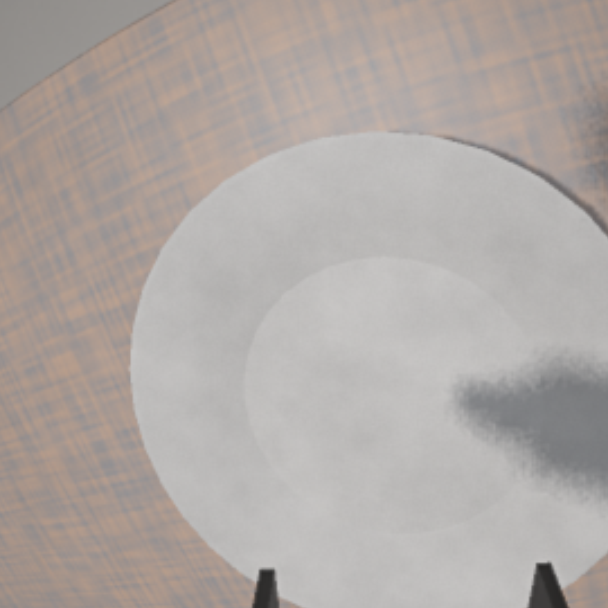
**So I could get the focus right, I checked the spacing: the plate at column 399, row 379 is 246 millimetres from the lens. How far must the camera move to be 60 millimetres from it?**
186 millimetres

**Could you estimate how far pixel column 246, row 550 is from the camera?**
278 millimetres

